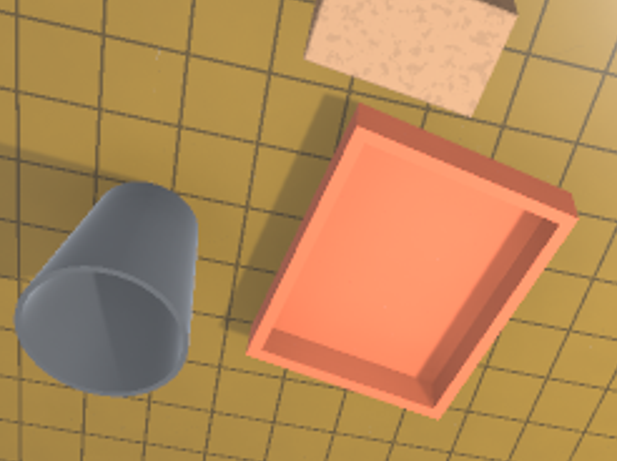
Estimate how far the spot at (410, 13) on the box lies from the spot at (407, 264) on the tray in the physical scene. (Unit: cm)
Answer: 18 cm.
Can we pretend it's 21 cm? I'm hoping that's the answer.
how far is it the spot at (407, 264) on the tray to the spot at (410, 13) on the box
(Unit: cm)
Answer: 18 cm.
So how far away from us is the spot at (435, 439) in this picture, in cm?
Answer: 58.2 cm.
